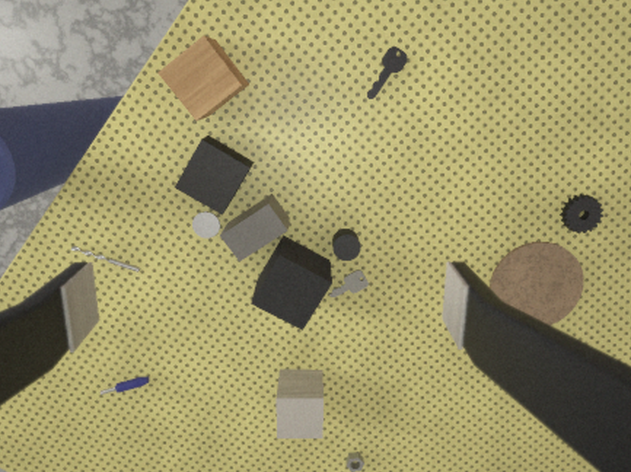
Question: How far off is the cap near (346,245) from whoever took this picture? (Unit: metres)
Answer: 0.417

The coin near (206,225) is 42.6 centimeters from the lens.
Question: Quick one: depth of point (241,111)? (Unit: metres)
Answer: 0.395

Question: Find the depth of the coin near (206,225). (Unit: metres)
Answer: 0.426

